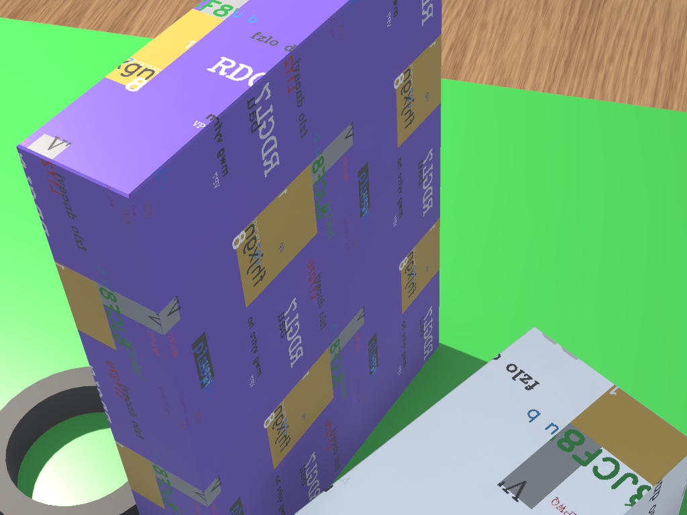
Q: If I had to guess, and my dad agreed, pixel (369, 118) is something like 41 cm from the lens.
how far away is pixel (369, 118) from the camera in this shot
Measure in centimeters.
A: 48.1
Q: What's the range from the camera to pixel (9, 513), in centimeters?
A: 57.2
